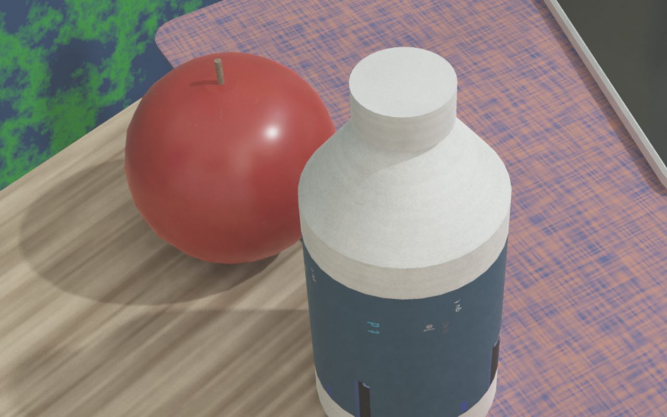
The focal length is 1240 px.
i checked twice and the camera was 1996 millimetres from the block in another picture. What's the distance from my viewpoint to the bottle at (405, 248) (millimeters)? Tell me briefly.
About 351 millimetres.

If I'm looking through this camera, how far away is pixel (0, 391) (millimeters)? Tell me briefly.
About 450 millimetres.

